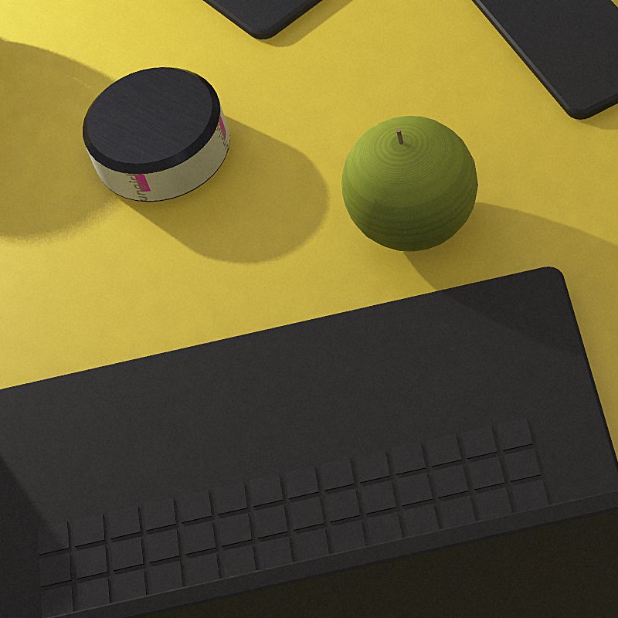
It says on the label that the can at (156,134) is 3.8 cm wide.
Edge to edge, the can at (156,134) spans 3.8 cm.
